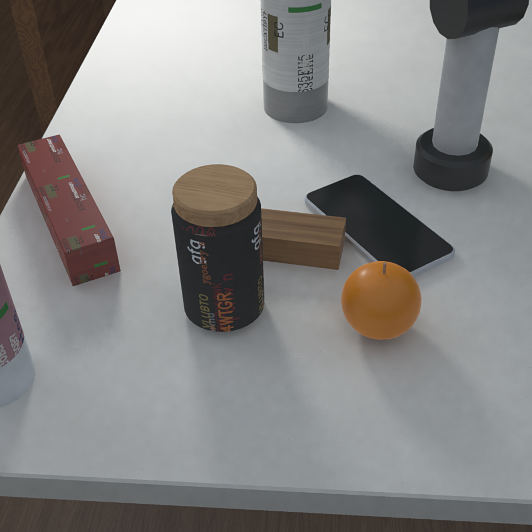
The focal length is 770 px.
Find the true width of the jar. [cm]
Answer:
6.7 cm
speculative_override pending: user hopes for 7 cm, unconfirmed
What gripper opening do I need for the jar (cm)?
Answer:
6.7 cm
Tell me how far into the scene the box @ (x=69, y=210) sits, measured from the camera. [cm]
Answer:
69.8 cm
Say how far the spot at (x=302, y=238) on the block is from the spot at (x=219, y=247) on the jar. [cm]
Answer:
13.2 cm
